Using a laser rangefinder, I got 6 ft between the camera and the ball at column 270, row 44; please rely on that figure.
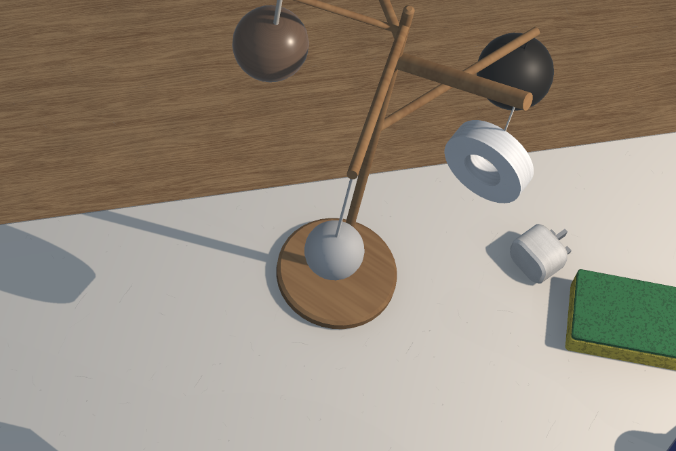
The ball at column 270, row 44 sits 6 ft from the camera.
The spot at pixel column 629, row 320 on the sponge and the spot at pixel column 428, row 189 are 1 ft apart.
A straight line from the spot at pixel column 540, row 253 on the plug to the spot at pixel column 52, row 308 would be 2 ft long.
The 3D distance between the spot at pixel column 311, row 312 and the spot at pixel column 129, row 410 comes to 0.8 ft.
